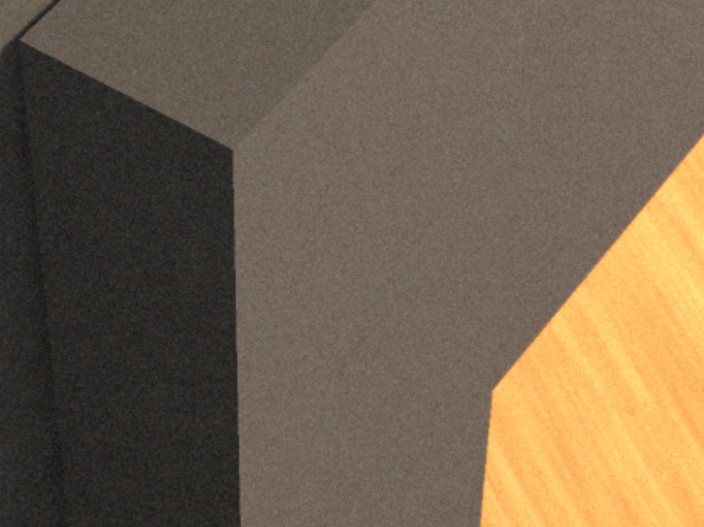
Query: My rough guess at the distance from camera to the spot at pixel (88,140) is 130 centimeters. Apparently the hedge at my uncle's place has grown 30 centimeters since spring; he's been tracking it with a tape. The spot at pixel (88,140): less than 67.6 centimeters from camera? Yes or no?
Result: Yes.
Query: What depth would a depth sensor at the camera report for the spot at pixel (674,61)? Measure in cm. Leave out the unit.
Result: 45.9
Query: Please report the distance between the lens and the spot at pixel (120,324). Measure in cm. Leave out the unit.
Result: 29.6
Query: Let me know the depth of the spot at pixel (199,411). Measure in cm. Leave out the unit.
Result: 29.8
